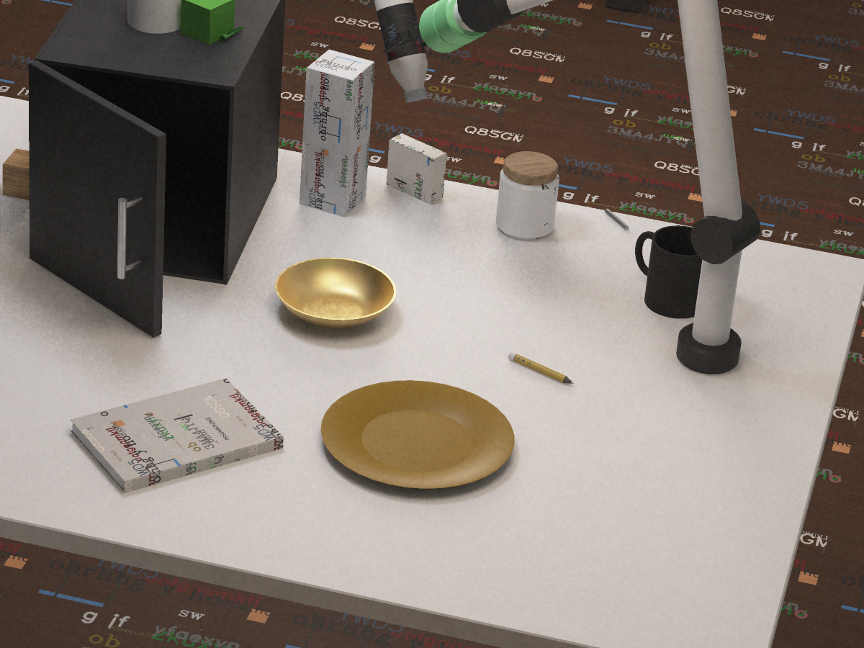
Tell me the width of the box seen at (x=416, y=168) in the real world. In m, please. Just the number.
0.09
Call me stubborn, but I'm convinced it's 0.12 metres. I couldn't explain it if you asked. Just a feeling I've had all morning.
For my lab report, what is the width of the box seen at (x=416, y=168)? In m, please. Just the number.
0.09
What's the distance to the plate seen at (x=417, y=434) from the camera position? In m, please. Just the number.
3.39
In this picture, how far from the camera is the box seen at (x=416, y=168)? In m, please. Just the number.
3.89
